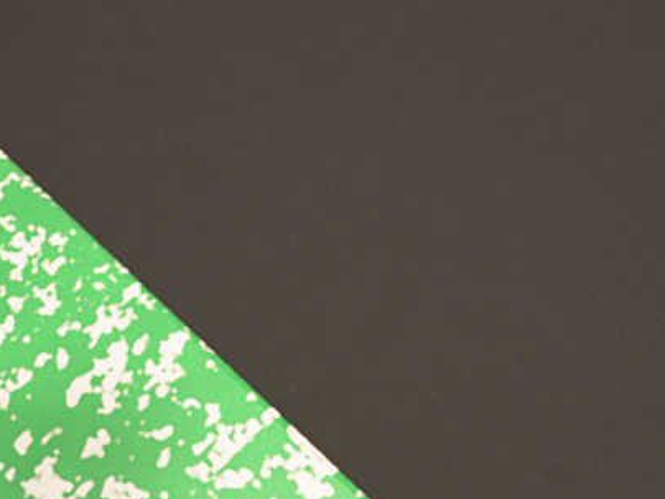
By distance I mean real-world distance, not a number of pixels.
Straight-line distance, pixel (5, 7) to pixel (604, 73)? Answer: ~1.5 meters
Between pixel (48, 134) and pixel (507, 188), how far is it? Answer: ~1 meter
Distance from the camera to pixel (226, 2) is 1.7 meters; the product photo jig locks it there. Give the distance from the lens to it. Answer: 1.7 meters
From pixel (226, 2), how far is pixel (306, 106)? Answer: ~0.4 meters
